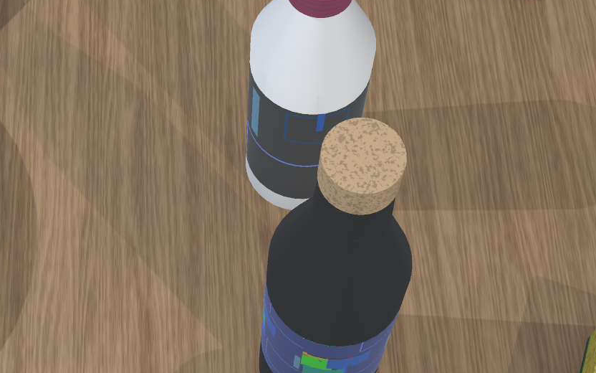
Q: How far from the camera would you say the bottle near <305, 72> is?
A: 555 mm.
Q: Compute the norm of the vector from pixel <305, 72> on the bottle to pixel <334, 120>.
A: 41 mm.
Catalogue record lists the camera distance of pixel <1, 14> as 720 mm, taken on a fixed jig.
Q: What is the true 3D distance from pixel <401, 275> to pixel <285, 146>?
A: 135 mm.
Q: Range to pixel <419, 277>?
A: 661 mm.
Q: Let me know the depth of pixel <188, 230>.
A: 665 mm.
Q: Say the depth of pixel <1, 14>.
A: 720 mm.
